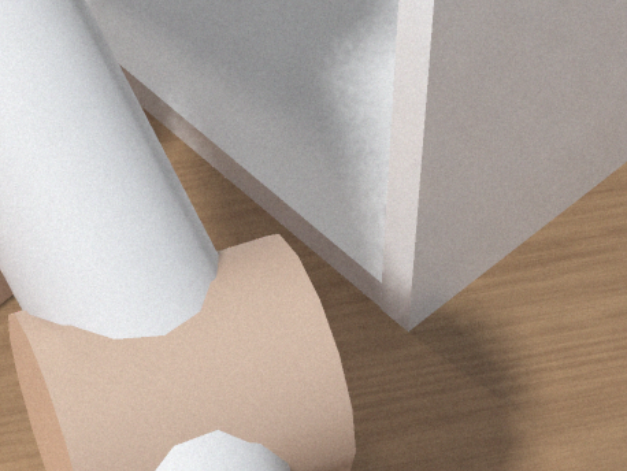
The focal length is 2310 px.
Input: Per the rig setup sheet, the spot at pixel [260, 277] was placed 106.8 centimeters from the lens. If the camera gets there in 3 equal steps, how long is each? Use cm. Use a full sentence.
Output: Going by the figure you gave, it's 35.6 centimeters.
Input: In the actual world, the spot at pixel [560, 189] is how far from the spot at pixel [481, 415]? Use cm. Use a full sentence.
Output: Taking depth into account, the spot at pixel [560, 189] and the spot at pixel [481, 415] are 15.9 centimeters apart.
